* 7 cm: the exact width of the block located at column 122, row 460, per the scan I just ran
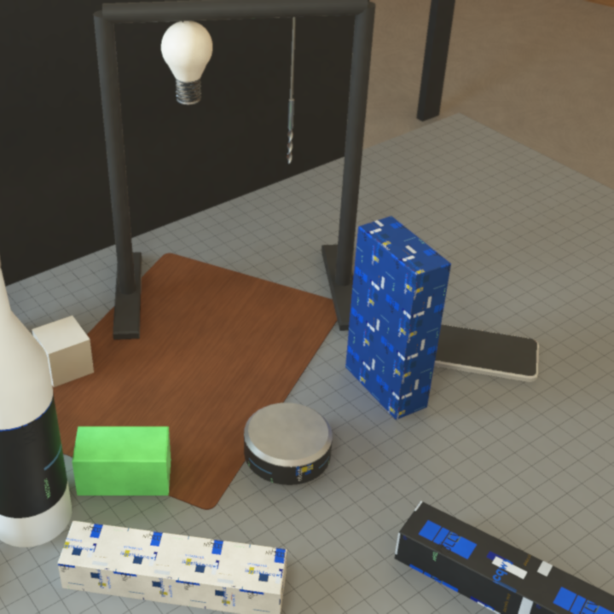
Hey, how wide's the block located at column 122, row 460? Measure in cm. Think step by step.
True size ~ 7.0 cm (given)
There's nothing to calculate: the width is 7.0 cm.
